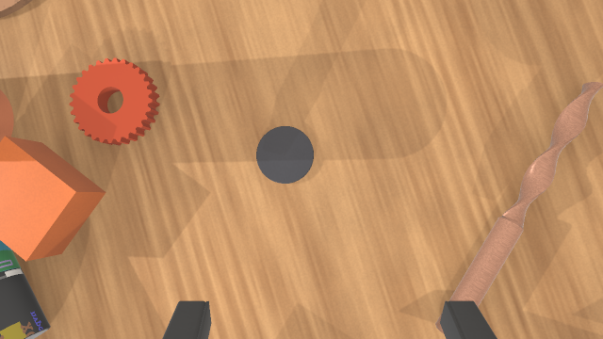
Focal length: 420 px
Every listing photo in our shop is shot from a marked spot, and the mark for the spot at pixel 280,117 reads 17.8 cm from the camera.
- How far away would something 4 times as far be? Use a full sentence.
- That would be 71.2 cm.
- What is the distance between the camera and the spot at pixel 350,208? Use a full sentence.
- The spot at pixel 350,208 sits 17.3 cm from the camera.
